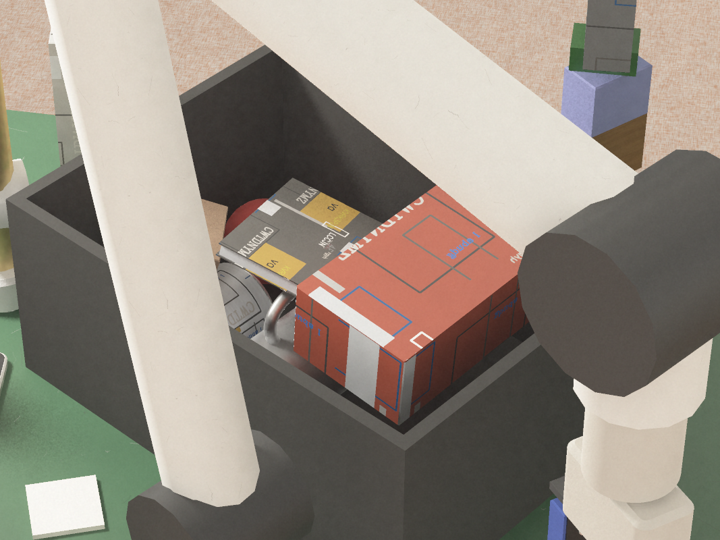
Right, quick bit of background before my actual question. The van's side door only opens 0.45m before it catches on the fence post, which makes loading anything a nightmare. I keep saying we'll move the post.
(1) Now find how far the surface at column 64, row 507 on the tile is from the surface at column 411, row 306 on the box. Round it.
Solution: approx. 0.3m
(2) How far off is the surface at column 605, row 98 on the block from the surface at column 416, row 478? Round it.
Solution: approx. 0.5m
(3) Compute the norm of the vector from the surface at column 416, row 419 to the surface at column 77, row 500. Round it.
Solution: approx. 0.3m
